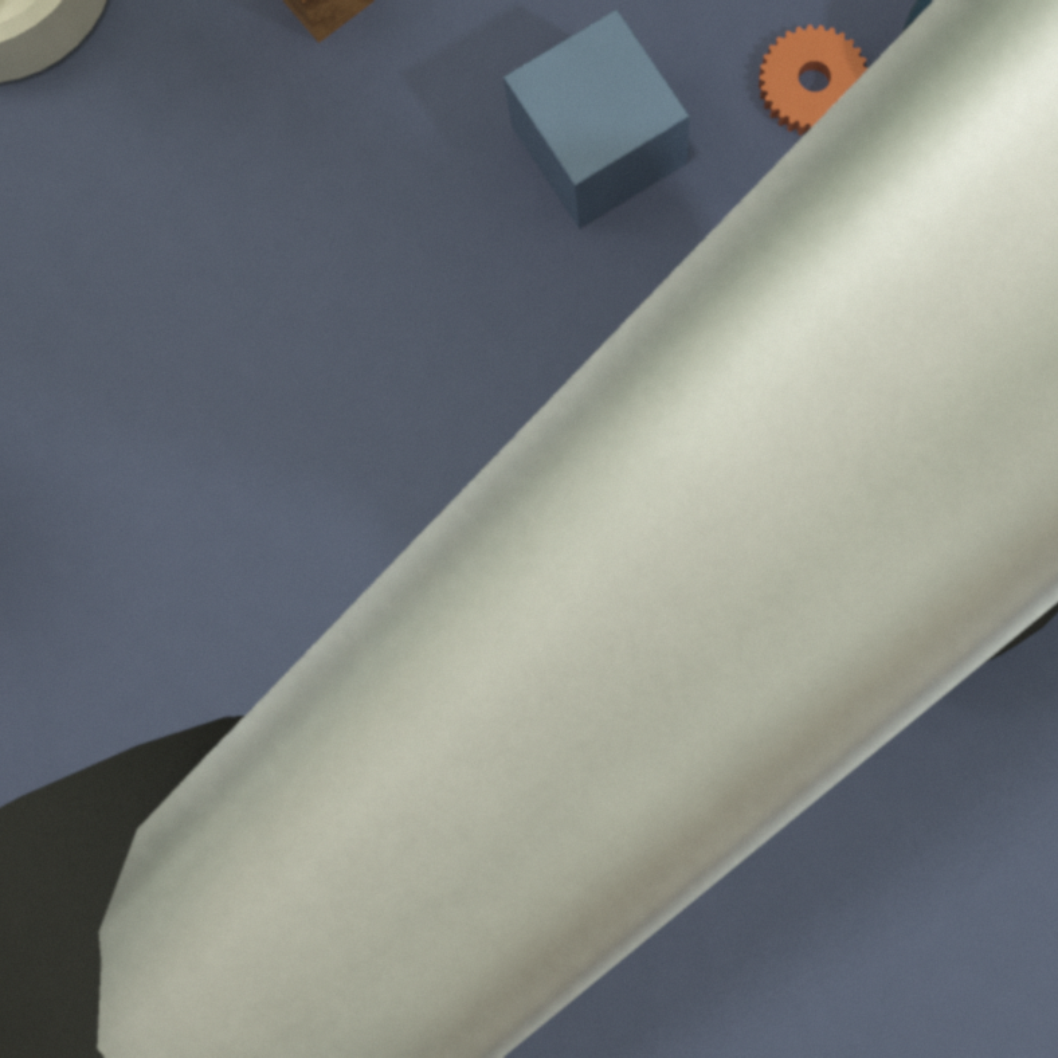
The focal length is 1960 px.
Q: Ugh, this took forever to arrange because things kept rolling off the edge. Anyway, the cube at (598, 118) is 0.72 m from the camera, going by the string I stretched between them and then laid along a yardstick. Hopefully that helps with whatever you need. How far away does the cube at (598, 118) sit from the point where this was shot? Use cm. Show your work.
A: Depth ~ 72.0 cm (from the question)
There's nothing to calculate: the depth is 72.0 cm.
